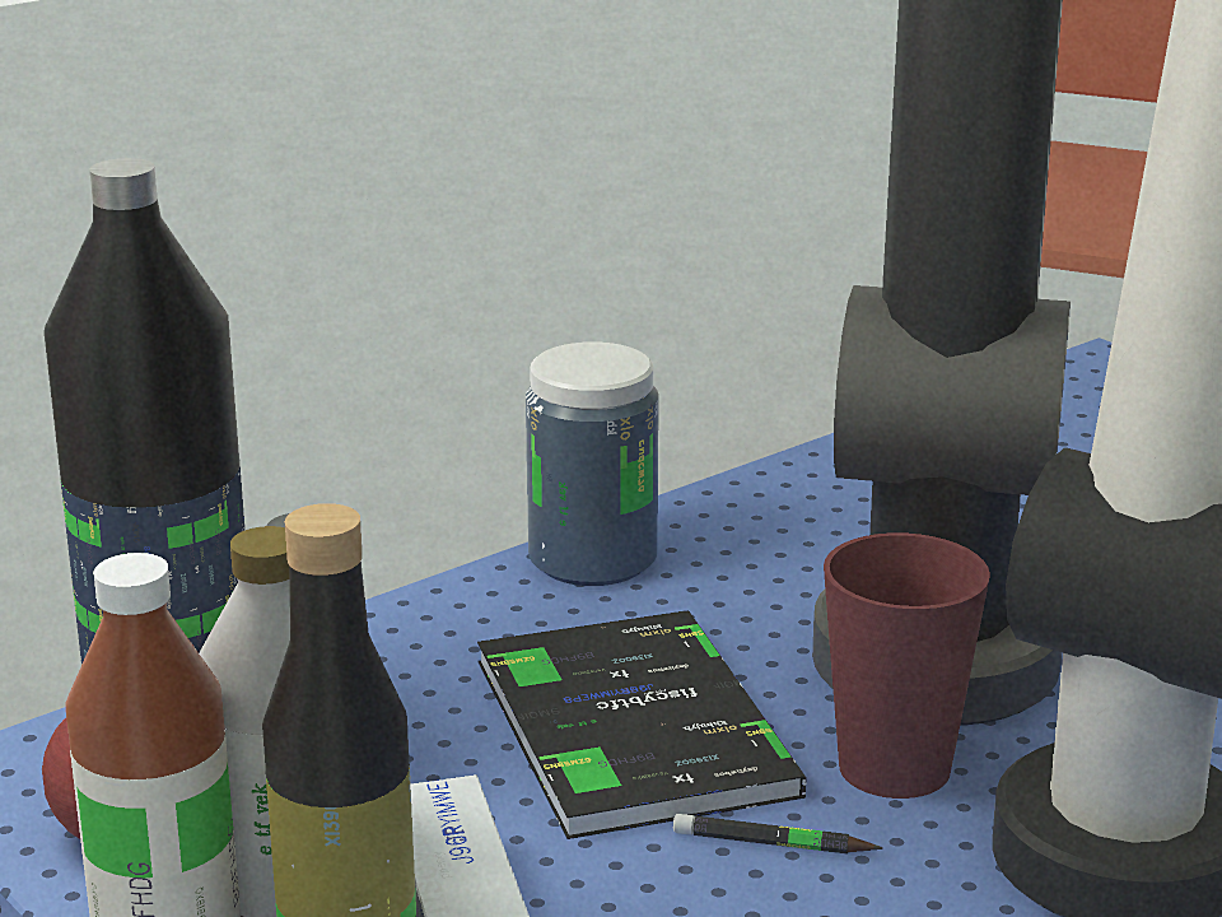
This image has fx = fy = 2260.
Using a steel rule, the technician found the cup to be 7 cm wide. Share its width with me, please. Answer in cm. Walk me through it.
Physical span ≈ 7.0 cm (as stated)
There's nothing to calculate: the width is 7.0 cm.
